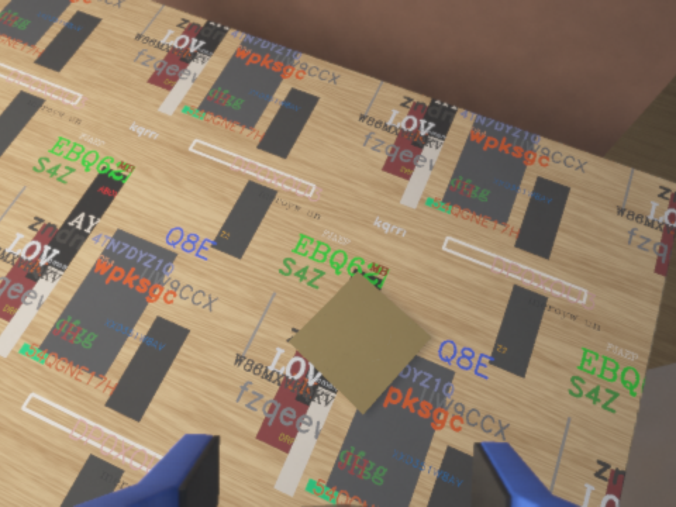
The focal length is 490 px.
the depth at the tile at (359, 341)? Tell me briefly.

Estimated at 41.1 cm.

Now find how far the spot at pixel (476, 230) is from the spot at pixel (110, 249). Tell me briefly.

roughly 33.6 cm

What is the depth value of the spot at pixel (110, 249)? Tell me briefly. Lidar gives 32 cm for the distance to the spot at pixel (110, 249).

Using the given value, 32 cm.

